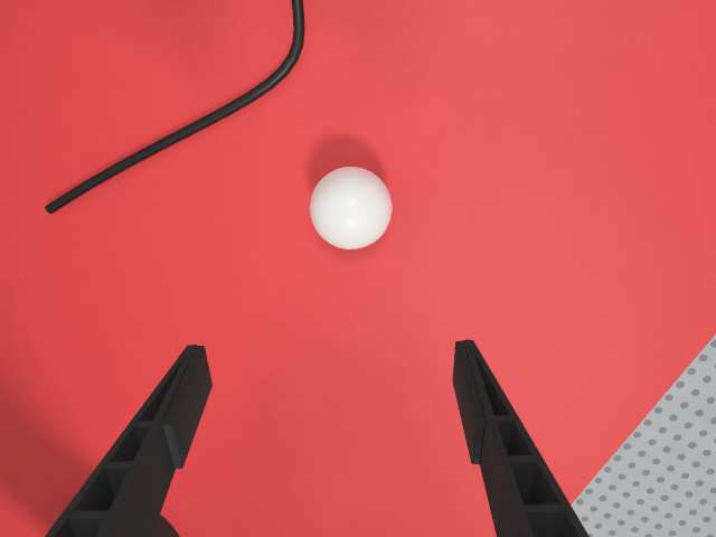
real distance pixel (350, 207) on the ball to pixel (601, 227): 12.7 cm
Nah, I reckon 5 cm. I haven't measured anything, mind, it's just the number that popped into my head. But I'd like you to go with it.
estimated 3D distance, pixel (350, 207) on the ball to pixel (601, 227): 12.7 cm
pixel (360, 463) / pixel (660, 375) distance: 17.9 cm
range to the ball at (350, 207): 23.6 cm
